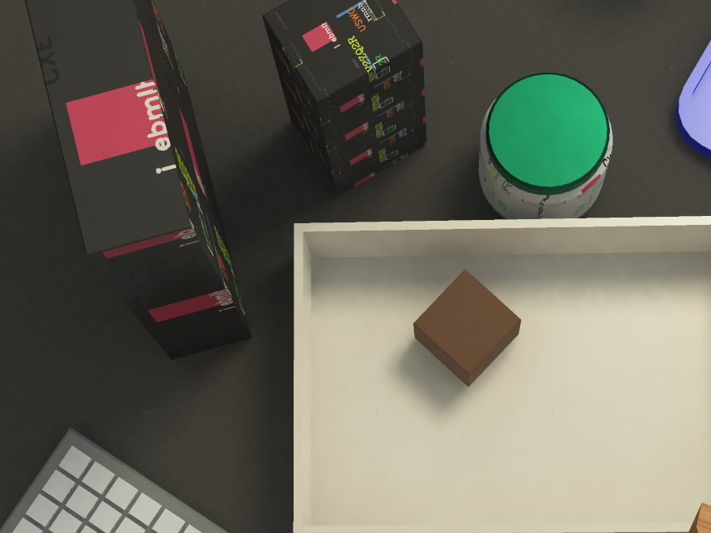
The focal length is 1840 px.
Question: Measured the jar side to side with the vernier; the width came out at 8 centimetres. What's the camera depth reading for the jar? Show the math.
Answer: True size = 8.0 cm (your figure)
Edge pixels: (480, 145), (611, 145)
Size in the image = 611 - 480 = 131 px
Depth = focal length * true size / size in the image = 1840 * 8.0 / 131 = 112.4 cm
